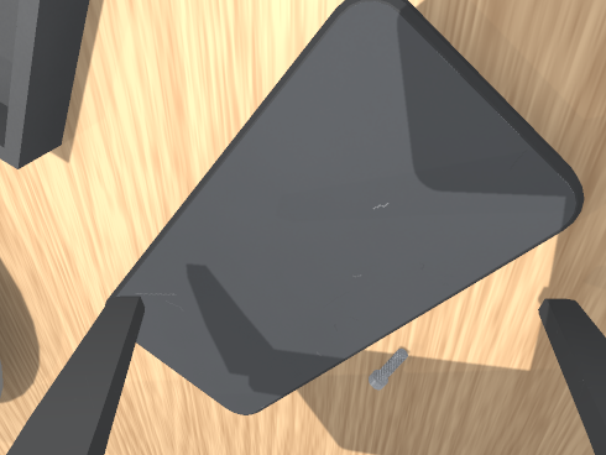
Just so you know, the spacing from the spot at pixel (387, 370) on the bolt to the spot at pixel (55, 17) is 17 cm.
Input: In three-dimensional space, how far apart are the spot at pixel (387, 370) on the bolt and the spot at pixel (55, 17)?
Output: You said it's 17 cm.
